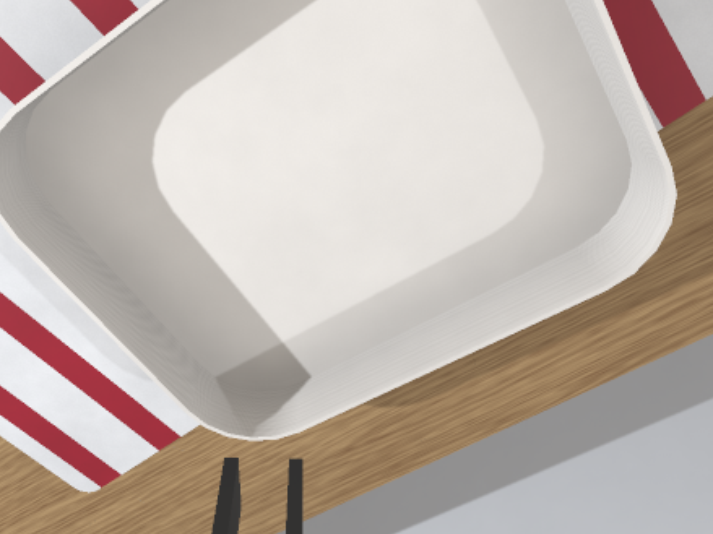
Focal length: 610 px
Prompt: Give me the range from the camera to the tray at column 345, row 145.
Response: about 28.6 cm

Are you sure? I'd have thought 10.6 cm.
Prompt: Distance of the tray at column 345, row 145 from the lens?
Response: about 28.6 cm

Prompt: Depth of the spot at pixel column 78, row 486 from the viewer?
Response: about 40.4 cm

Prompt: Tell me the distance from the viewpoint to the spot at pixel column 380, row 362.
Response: about 33.4 cm

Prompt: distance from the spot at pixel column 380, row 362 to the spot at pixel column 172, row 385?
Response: about 11.1 cm

